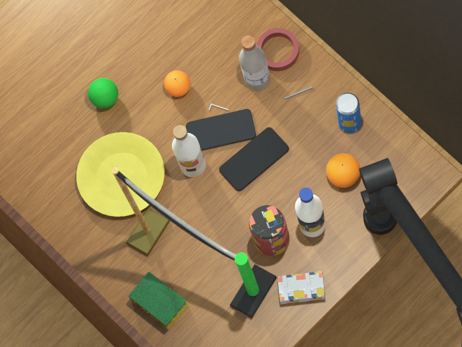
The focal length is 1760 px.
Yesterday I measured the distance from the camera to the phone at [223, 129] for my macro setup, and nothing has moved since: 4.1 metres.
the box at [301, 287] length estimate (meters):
0.1
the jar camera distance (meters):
3.9
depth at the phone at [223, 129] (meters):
4.1
